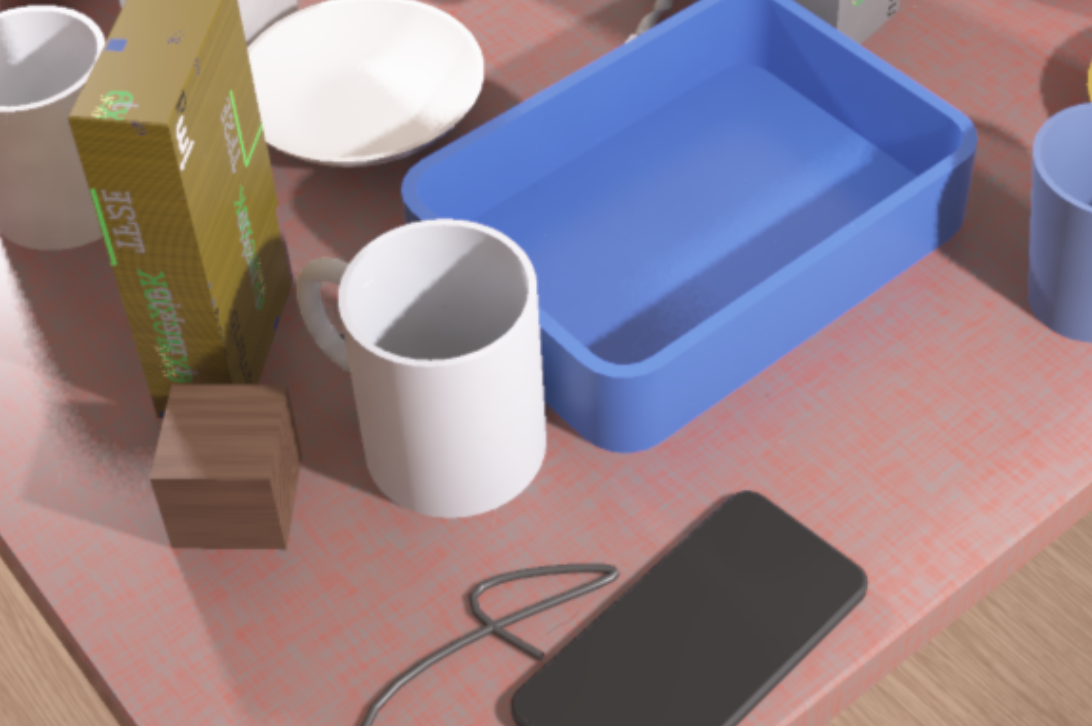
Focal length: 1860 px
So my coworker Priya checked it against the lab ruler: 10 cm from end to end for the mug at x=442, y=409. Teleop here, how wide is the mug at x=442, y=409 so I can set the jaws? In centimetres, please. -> 7 cm.
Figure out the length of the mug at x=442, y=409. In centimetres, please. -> 10 cm.
